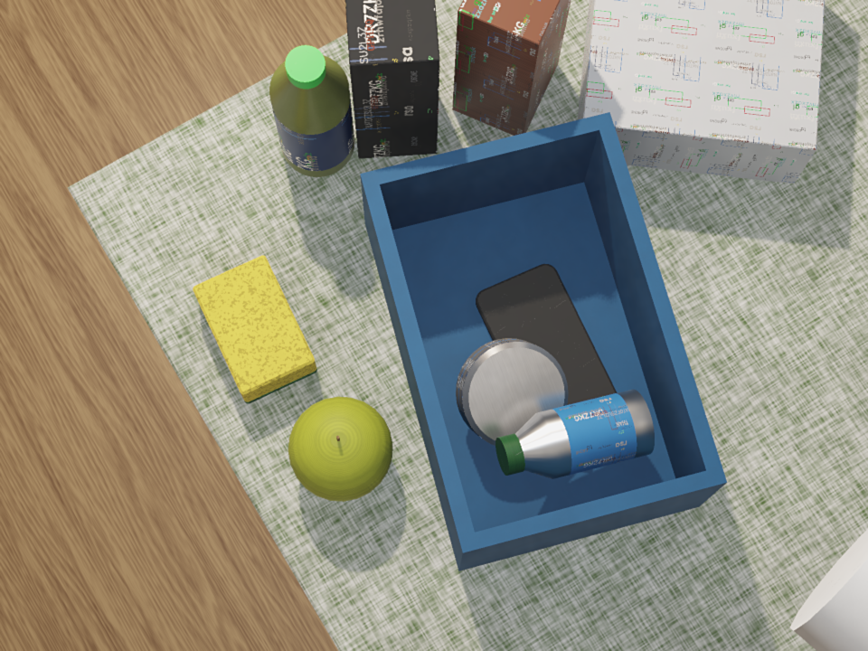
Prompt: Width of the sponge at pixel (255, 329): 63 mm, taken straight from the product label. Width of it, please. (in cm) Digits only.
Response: 6.3

